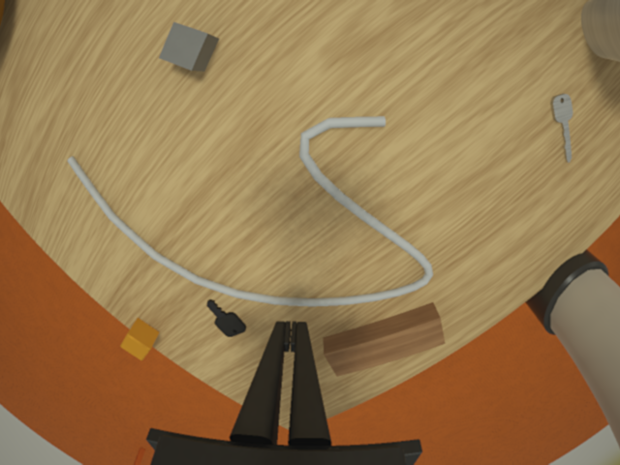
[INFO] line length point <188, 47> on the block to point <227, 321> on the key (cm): 20.7
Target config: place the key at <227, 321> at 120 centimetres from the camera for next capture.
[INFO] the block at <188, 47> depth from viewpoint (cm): 14.6
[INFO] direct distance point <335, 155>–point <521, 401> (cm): 216.2
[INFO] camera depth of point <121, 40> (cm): 16
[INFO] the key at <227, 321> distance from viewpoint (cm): 25.5
